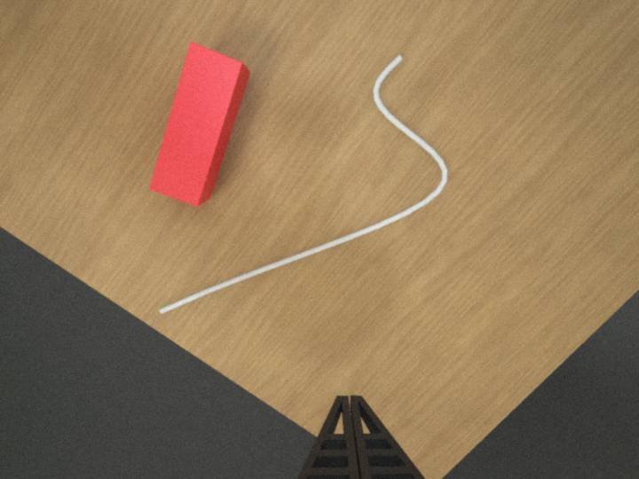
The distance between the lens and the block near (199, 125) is 27cm.
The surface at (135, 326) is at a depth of 135cm.
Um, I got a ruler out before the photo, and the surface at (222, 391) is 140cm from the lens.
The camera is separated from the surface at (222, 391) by 140cm.
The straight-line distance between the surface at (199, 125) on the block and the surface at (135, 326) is 124cm.
